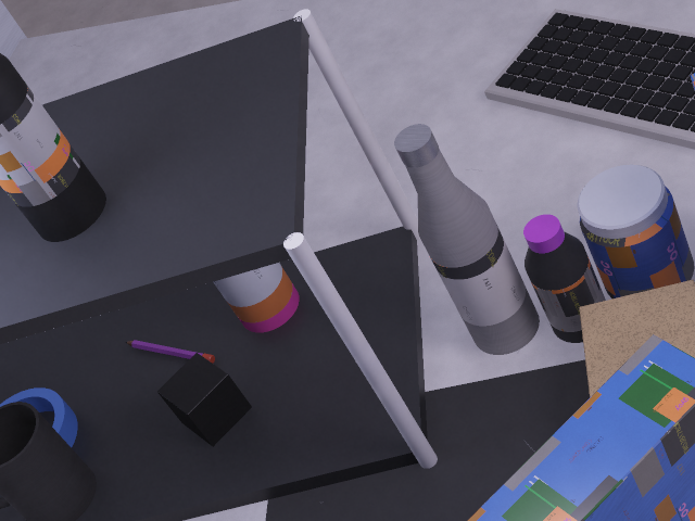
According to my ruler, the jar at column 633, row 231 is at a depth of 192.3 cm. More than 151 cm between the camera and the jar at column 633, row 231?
yep

